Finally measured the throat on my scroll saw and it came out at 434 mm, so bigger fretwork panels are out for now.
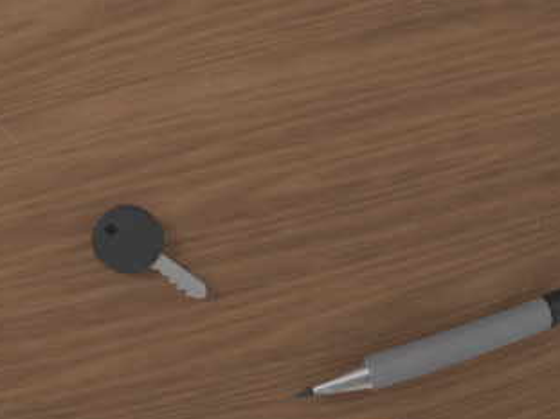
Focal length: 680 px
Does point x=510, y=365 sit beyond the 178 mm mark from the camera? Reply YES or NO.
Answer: YES
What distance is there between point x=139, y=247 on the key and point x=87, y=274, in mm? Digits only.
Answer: 22
